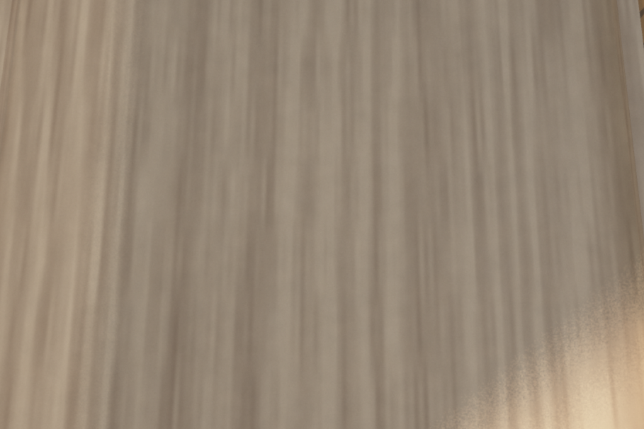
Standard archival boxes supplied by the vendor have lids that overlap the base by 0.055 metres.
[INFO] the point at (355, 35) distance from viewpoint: 0.484 metres
